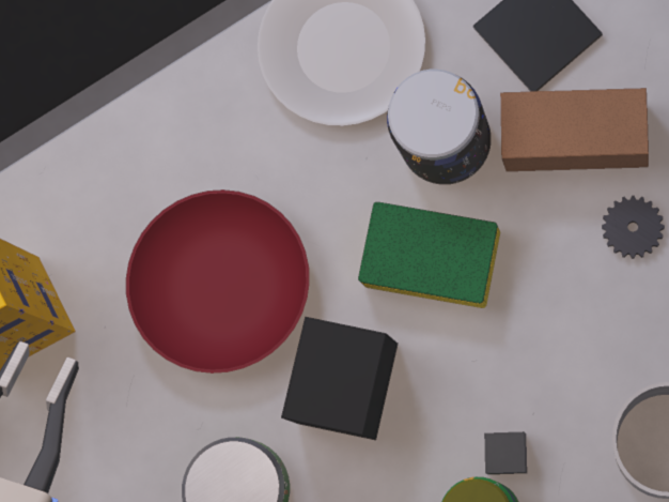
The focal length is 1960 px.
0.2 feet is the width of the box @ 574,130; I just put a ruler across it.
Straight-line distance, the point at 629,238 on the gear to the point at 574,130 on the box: 0.3 feet.
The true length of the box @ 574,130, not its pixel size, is 0.4 feet.
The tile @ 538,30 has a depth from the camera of 5.1 feet.
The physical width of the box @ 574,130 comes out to 0.2 feet.
